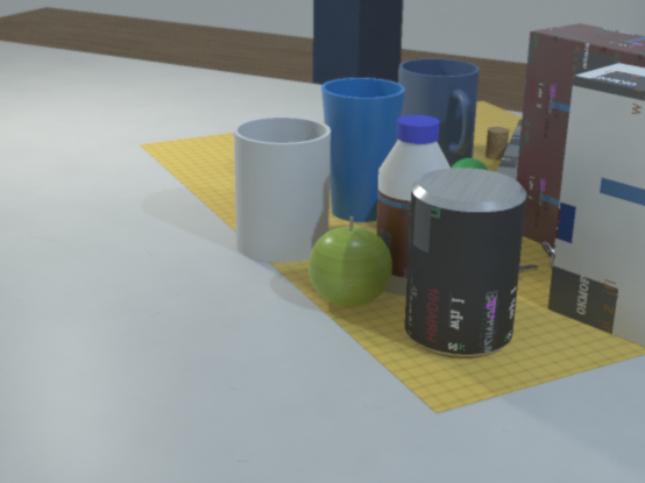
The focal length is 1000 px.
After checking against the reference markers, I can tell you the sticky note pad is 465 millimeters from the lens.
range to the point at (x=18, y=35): 5894 millimeters
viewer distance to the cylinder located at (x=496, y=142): 1043 millimeters
